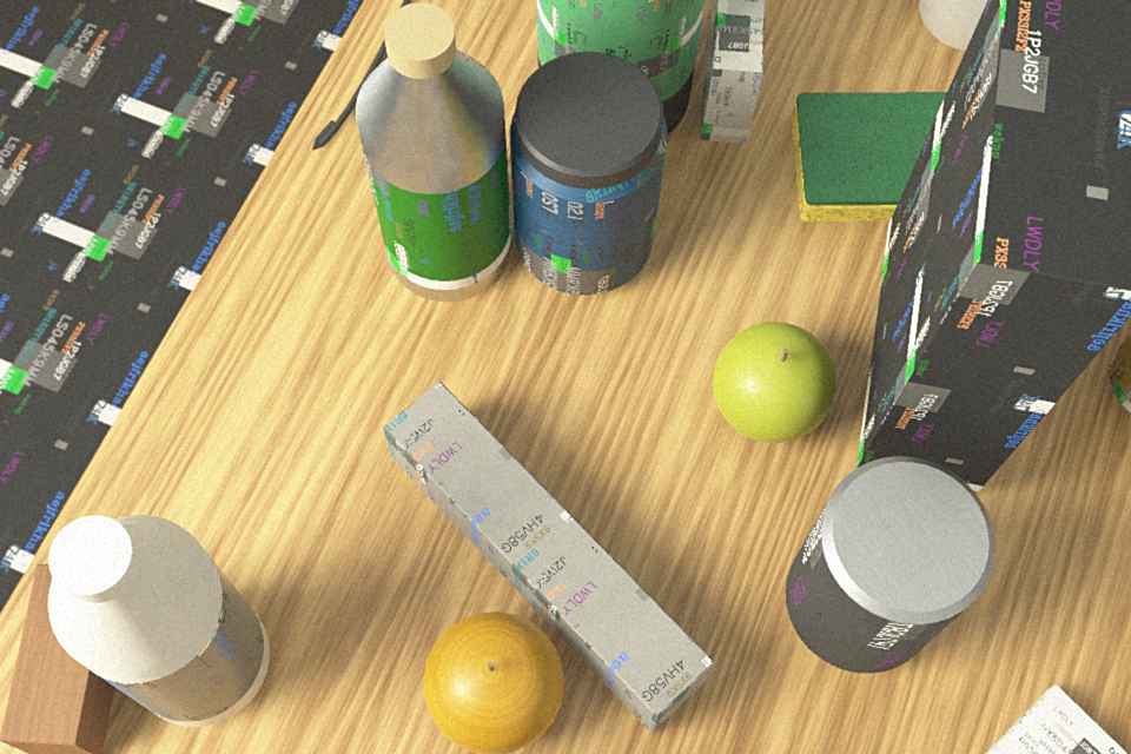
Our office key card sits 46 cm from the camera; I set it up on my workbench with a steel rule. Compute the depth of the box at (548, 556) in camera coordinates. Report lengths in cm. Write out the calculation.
Physical size ≈ 4.4 cm
Edges: (513, 584), (577, 522)
Apparent size = sqrt((577 - 513)^2 + (584 - 522)^2) = 89 px
Focal length ≈ 1400 px
Distance = focal length * physical size / apparent size = 1400 * 4.4 / 89 = 69.2 cm
